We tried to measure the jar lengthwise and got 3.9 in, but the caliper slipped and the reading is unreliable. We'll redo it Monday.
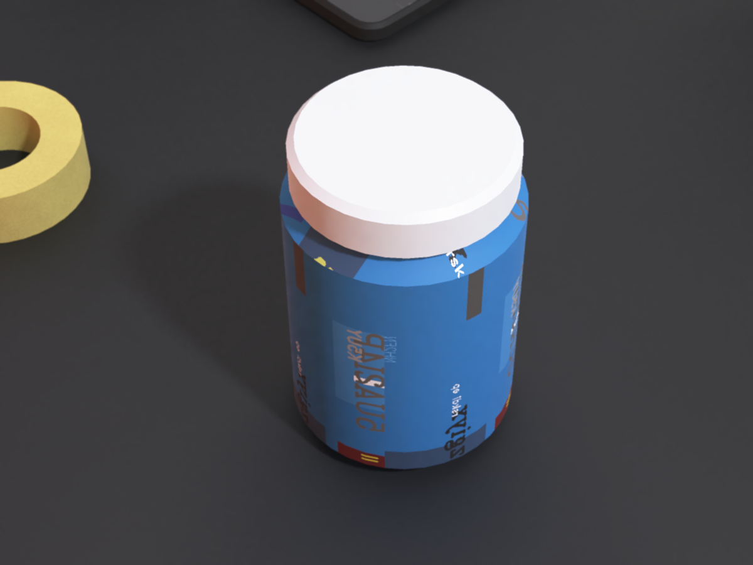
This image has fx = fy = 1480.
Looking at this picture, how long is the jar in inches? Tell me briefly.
4.3 in or so.
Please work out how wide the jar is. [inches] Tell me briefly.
Roughly 2.4 in.
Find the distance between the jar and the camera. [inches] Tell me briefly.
Close to 13.8 in.
